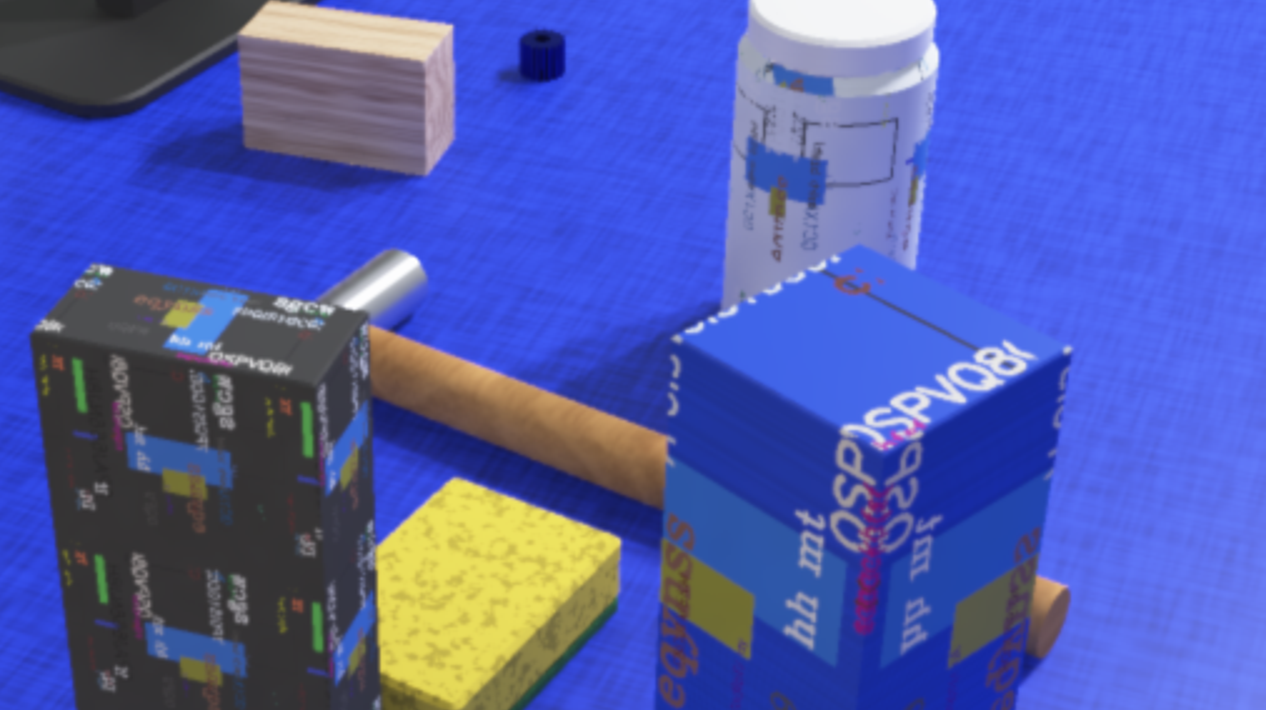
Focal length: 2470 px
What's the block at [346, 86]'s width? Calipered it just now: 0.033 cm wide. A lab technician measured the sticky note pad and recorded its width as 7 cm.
That 0.033 cm doesn't fit this picture. I'd estimate 6.5 cm.

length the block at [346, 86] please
9.4 cm

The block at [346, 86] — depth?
107.7 cm

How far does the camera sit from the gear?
115 cm

